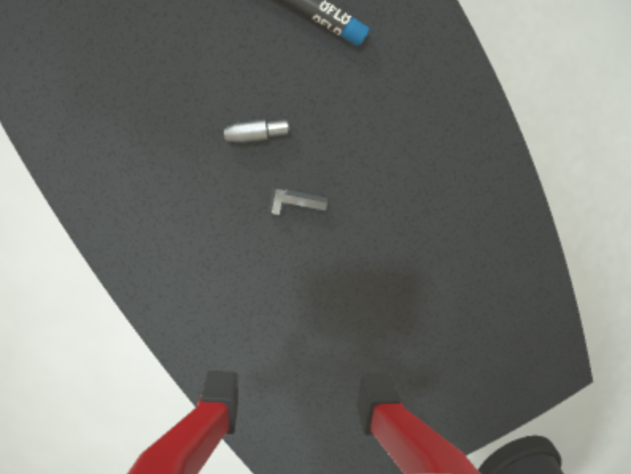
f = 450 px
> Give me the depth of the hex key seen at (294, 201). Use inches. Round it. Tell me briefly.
That's 11 in.
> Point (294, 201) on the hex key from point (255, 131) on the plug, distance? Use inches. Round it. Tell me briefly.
Around 2 in.
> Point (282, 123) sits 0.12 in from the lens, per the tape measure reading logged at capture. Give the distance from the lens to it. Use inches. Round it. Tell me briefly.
That 0.12 in doesn't fit this picture. I'd estimate 10 in.
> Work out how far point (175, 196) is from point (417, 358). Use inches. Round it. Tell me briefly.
Estimated: 8 in.
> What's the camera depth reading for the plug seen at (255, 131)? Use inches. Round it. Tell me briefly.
The depth is 10 in.
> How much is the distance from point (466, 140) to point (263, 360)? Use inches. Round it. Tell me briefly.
I'd say 8 in.
